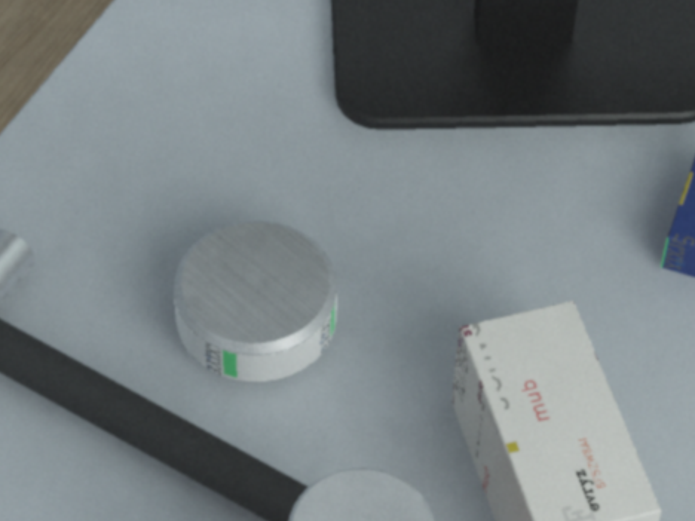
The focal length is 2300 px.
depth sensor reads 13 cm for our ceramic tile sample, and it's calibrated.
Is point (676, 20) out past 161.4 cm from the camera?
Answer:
no
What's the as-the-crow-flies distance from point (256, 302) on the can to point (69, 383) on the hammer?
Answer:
~10.5 cm
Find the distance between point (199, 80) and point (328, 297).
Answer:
~19.2 cm
